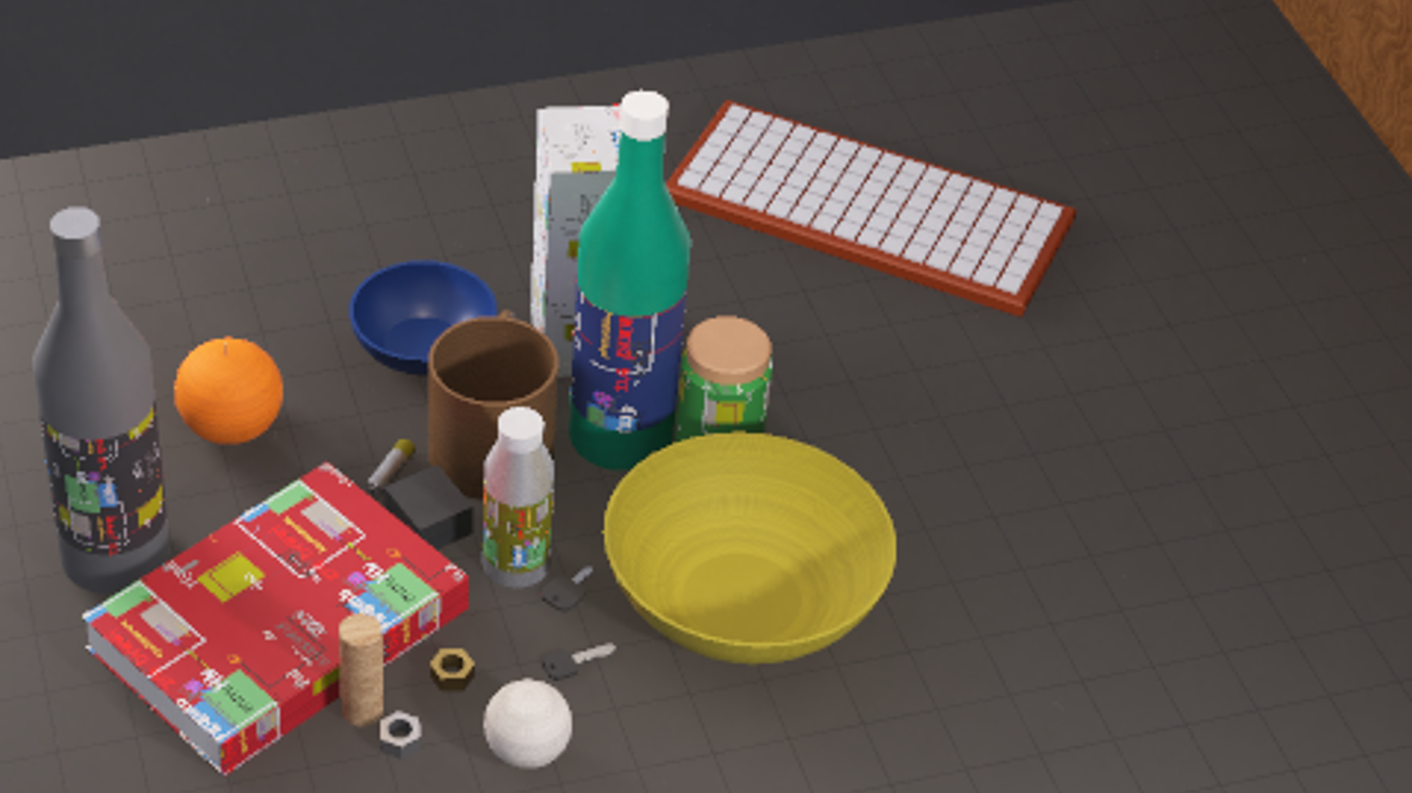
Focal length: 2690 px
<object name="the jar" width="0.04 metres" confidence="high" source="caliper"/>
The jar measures 0.04 metres across.
